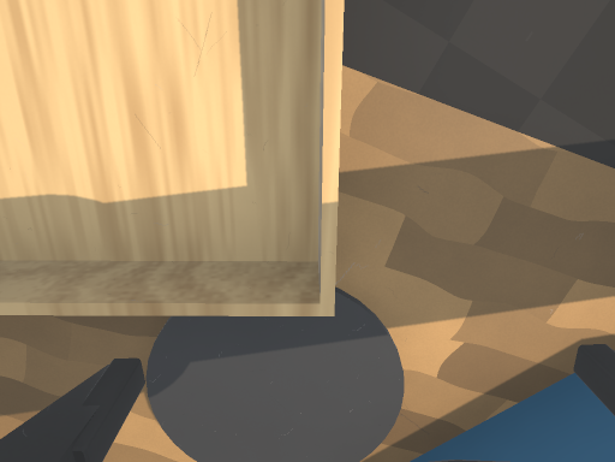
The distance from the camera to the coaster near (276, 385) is 6.4 inches.
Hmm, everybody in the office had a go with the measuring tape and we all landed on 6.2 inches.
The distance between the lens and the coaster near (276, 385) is 6.2 inches.
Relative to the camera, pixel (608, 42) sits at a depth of 4.7 inches.
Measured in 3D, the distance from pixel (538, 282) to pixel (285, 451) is 4.7 inches.
